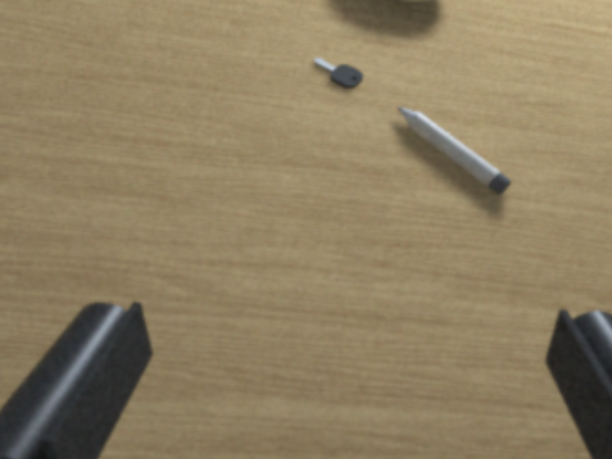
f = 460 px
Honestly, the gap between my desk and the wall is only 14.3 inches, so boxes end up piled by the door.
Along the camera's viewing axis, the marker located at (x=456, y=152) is 11.7 inches out.
